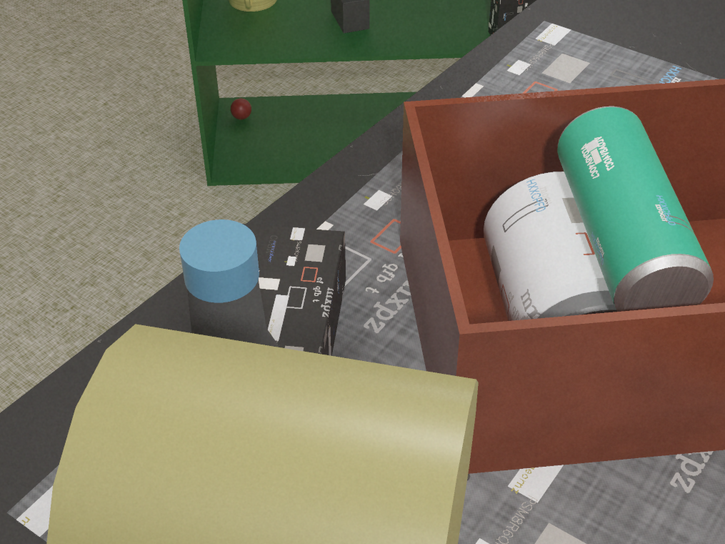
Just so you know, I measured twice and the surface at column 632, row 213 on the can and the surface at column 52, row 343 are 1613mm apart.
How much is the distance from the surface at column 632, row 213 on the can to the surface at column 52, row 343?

1613mm

